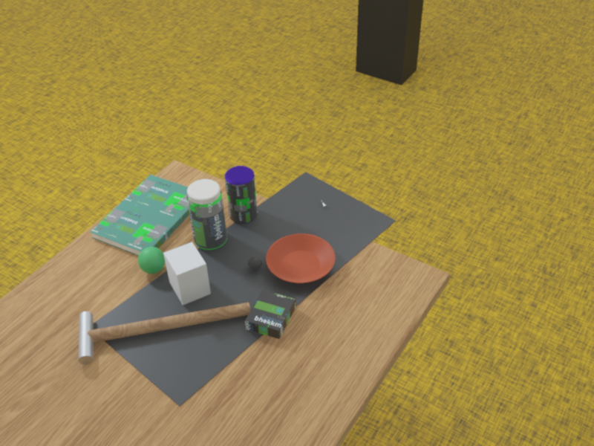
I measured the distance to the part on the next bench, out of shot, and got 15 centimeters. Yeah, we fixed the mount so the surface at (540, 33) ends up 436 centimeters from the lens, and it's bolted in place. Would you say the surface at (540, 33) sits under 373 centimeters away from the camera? no
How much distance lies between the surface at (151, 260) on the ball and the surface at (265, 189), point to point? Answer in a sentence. I get 155 centimeters.
